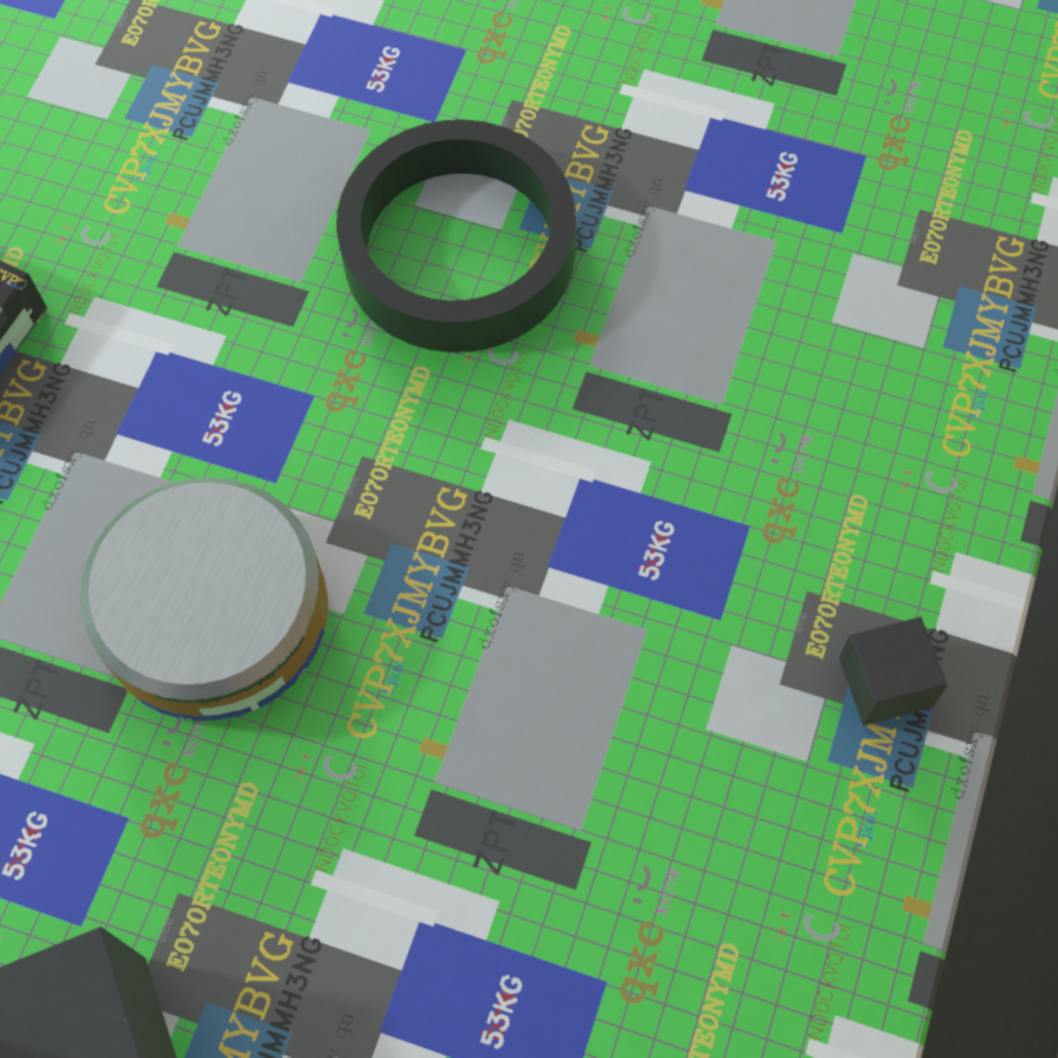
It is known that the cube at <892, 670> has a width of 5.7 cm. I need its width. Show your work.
Actual size = 5.7 cm (your figure)
Answer: 5.7 cm
